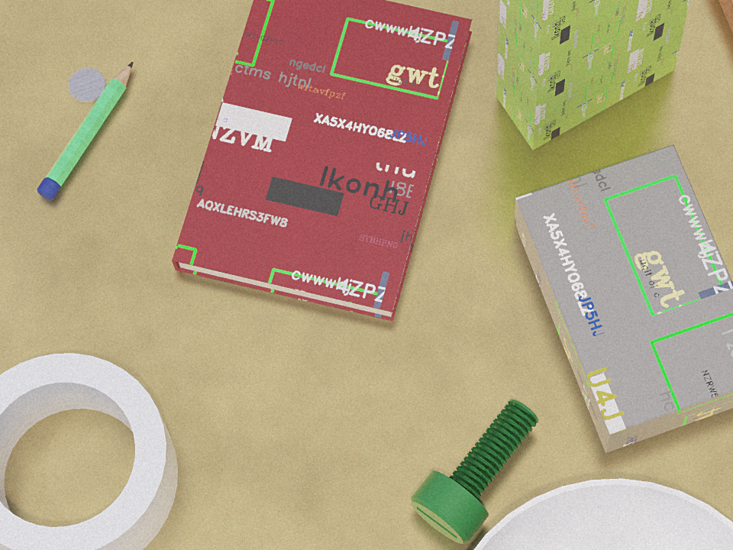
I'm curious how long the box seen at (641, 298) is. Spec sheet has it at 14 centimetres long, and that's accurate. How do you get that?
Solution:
Actual size = 14.0 cm (given)
So the length is 14.0 cm.
